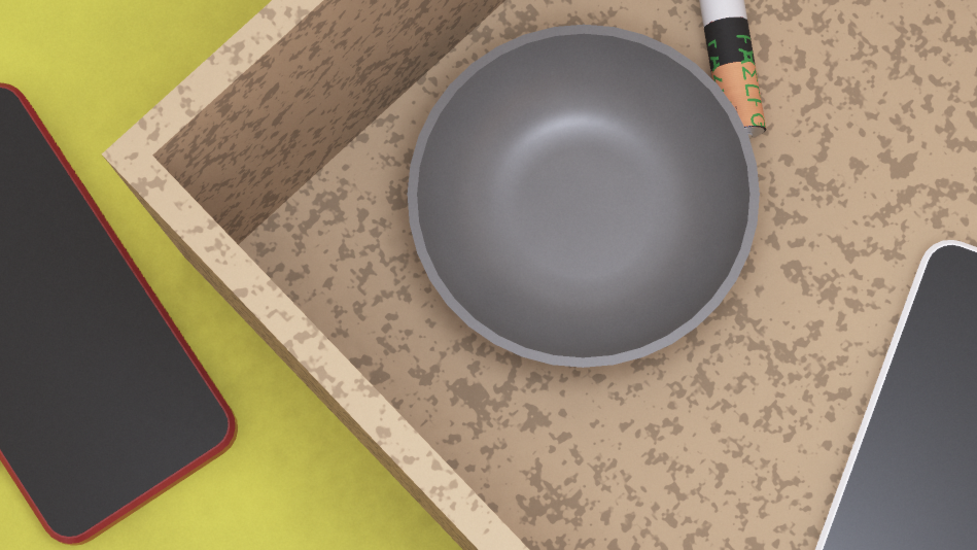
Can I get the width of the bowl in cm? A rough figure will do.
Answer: 11
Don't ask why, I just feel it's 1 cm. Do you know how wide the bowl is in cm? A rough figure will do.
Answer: 11
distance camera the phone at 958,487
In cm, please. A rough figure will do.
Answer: 72
